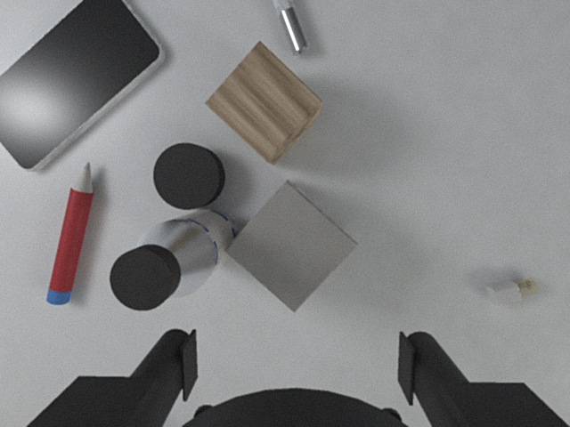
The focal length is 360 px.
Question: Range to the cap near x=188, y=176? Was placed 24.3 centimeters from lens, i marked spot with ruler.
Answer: 24.3 centimeters.

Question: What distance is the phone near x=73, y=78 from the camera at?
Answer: Approx. 25.3 centimeters.

